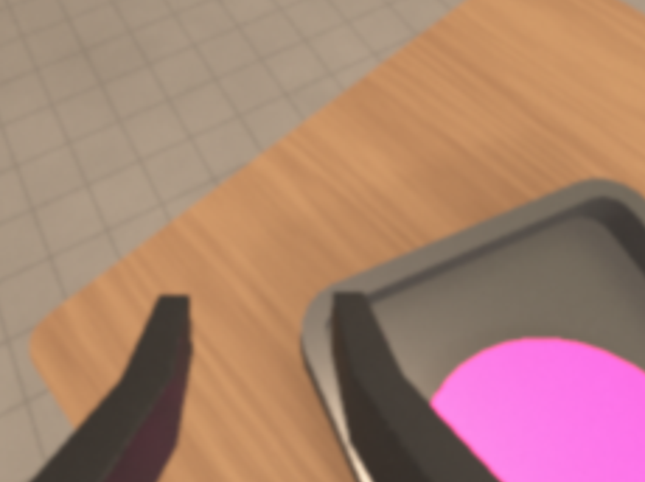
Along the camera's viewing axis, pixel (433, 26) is 24.9 cm out.
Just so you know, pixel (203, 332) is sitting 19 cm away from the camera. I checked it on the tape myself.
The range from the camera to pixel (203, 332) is 19 cm.
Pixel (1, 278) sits 19.2 cm from the camera.
